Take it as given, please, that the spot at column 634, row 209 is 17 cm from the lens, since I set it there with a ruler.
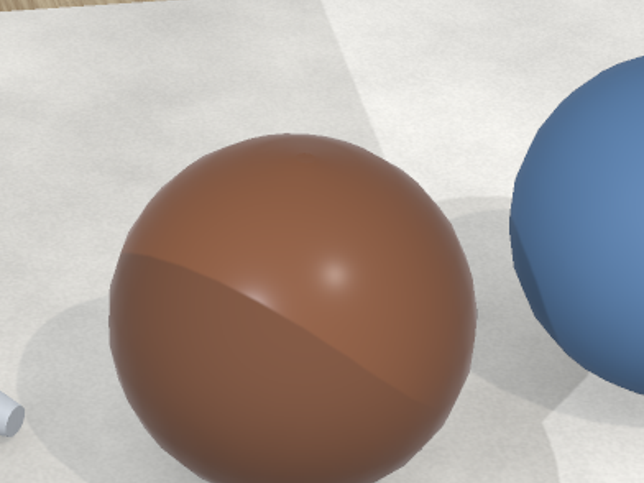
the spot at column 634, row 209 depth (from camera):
17 cm
